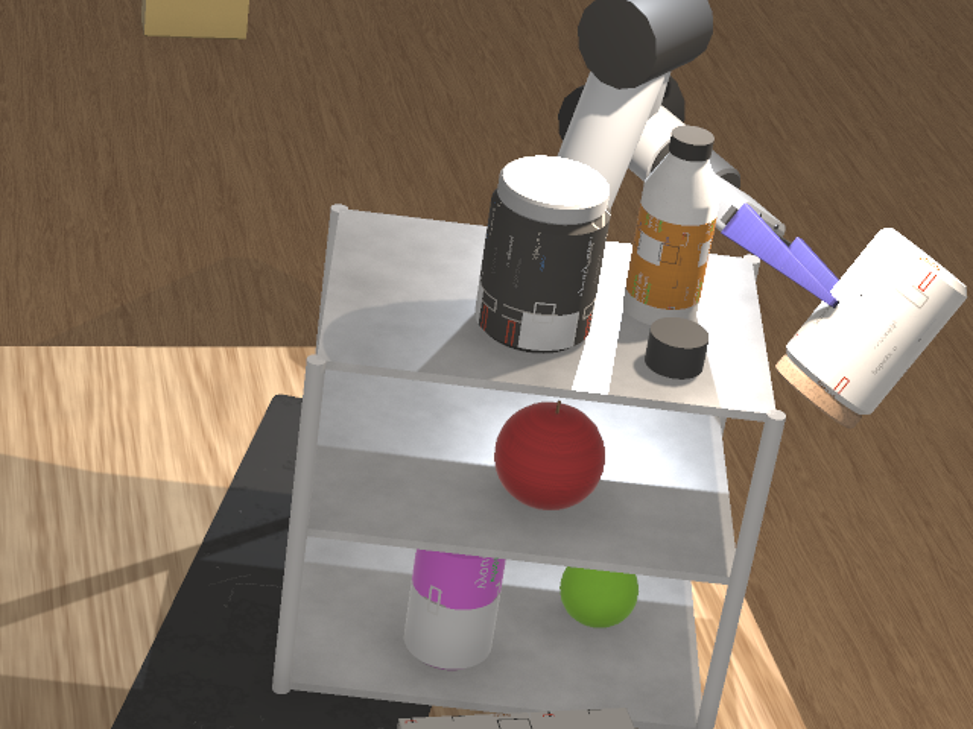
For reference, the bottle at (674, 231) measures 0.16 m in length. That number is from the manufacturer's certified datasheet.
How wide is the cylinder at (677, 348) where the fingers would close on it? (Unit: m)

0.04 m.

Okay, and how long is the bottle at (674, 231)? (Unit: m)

0.16 m.

